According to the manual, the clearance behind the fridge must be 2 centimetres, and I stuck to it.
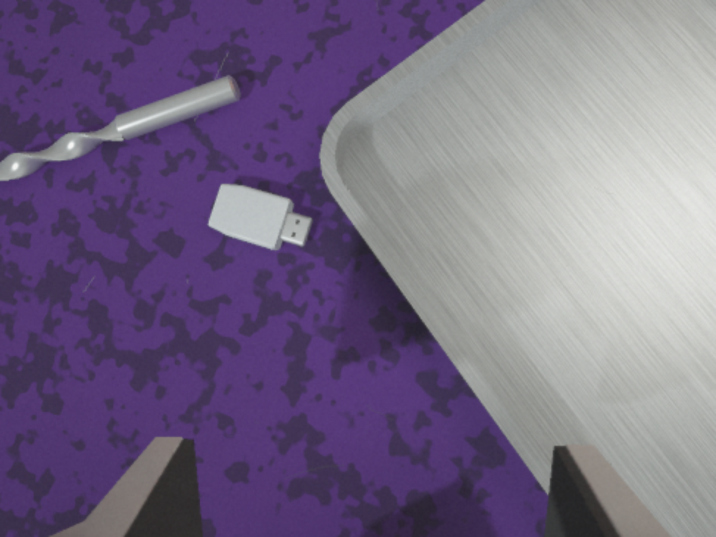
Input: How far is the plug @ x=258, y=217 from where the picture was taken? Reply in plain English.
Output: The plug @ x=258, y=217 is at a depth of 13.5 centimetres.
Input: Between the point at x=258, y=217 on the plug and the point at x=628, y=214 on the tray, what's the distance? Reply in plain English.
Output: As the crow flies, the point at x=258, y=217 on the plug to the point at x=628, y=214 on the tray is 9.6 centimetres.
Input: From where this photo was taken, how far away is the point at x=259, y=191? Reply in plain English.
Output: The depth at the point at x=259, y=191 is 13.6 centimetres.
